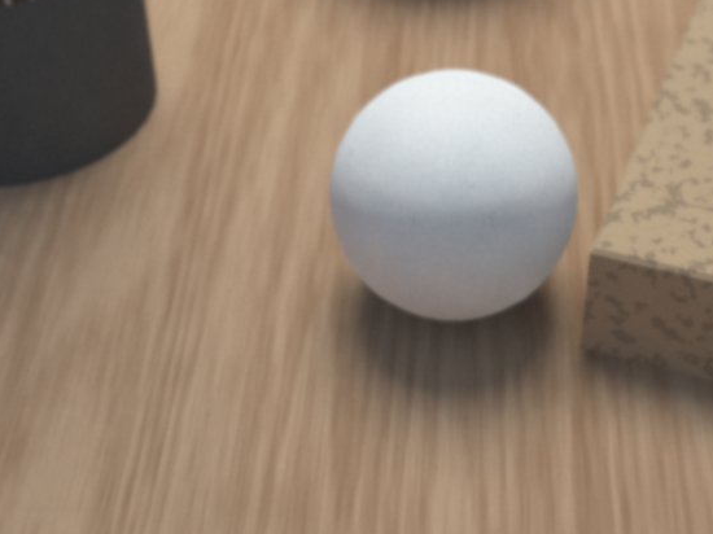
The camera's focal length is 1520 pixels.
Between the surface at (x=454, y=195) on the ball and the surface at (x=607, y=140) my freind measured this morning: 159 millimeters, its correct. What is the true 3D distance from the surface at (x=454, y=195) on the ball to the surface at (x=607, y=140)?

159 millimeters

